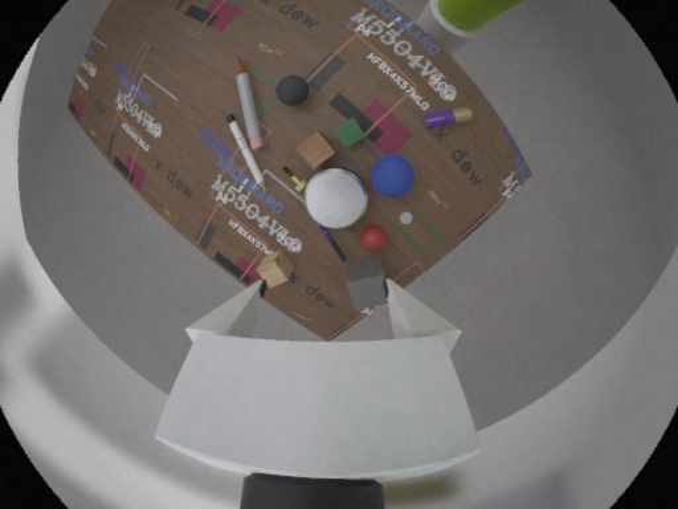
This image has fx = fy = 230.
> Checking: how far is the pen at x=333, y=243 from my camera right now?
approximately 35.8 cm
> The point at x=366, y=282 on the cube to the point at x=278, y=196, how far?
approximately 18.3 cm
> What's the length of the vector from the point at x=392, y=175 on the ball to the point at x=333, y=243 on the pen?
approximately 14.6 cm
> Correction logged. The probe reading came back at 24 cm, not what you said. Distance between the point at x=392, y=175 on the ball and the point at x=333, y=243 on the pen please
24 cm
